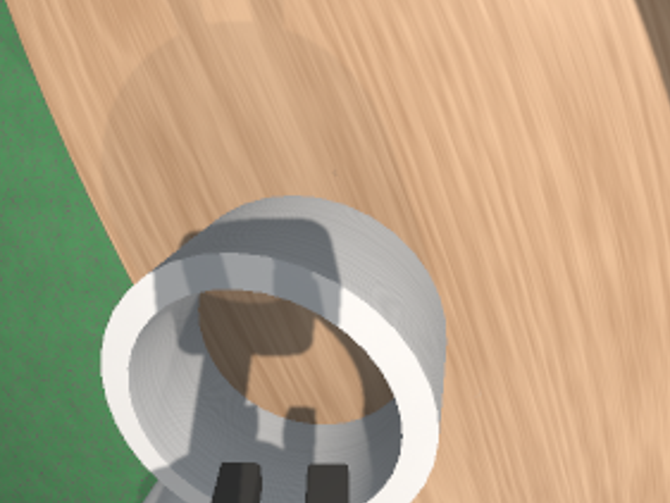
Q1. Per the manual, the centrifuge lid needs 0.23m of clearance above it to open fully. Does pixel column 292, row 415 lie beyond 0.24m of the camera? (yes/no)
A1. no

